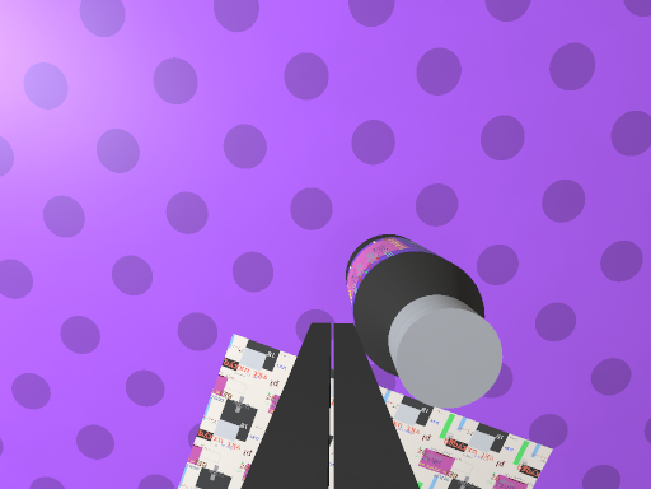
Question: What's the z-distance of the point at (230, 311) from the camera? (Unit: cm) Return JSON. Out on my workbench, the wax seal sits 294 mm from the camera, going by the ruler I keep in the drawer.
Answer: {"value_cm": 20.3}

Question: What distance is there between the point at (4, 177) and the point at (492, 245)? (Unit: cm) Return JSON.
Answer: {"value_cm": 27.8}

